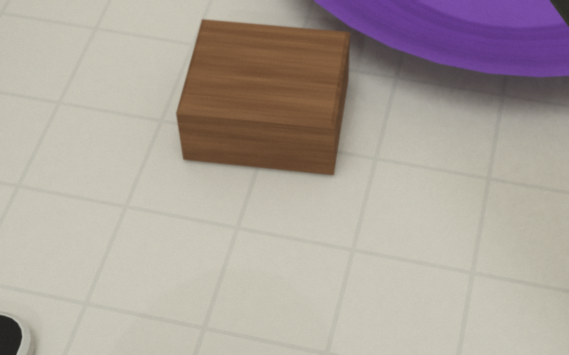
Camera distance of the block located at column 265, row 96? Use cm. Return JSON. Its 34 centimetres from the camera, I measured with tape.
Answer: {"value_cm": 34}
